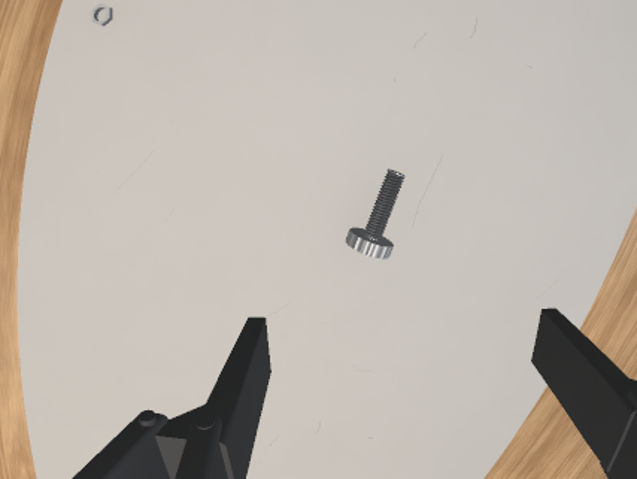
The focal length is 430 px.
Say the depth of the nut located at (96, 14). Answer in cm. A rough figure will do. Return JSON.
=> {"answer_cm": 17}
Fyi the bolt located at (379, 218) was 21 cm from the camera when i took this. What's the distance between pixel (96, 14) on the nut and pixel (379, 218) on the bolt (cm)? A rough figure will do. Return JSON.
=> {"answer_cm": 18}
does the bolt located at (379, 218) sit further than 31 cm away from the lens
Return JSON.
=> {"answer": false}
